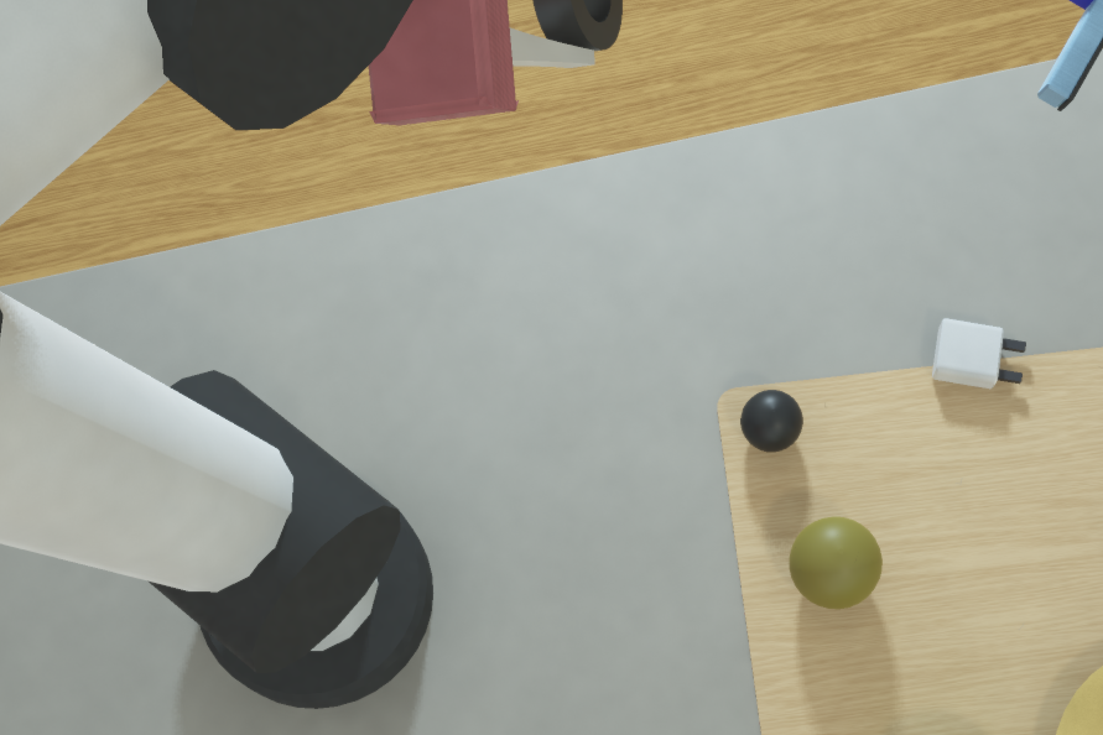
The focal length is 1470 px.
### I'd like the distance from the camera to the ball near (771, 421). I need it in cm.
91.4 cm

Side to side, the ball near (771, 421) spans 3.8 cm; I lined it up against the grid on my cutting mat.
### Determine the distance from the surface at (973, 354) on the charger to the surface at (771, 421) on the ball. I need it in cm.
14.4 cm

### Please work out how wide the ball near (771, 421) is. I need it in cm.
3.8 cm

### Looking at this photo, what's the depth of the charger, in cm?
94.8 cm

